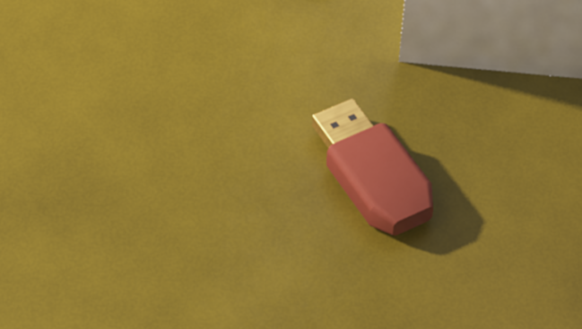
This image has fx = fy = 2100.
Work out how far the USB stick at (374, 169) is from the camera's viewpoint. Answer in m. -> 0.524
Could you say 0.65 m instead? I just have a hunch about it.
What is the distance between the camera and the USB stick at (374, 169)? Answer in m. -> 0.524
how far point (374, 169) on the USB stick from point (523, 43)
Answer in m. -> 0.057
